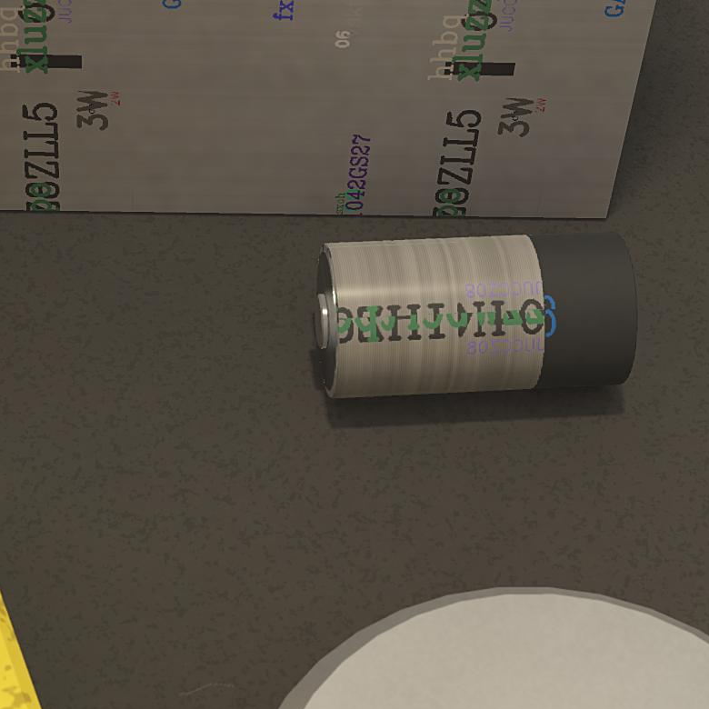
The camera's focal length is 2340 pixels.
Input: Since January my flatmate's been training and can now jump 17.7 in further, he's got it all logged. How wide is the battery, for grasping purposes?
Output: Approximately 1 in.
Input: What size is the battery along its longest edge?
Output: Maybe 2.1 in.
